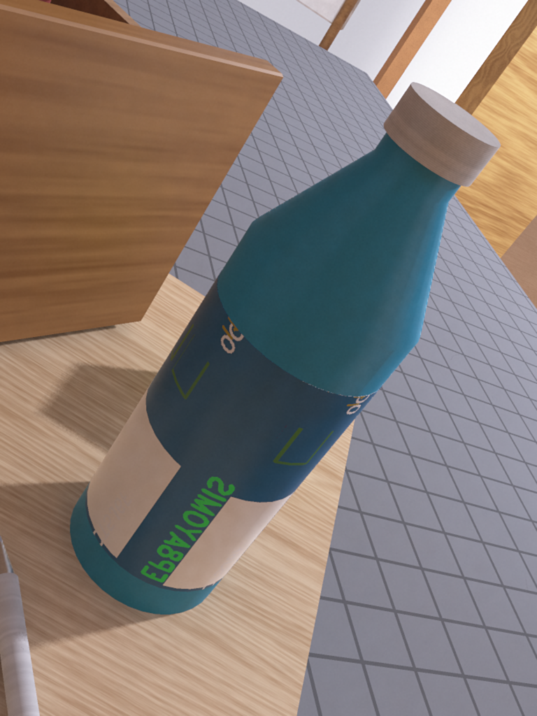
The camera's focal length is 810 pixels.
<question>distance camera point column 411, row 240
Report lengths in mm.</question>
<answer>224 mm, roughly.</answer>
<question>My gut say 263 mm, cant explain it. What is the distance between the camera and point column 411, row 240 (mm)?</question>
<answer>Estimated at 224 mm.</answer>
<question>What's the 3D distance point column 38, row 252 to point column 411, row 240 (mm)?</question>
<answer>Just about 164 mm.</answer>
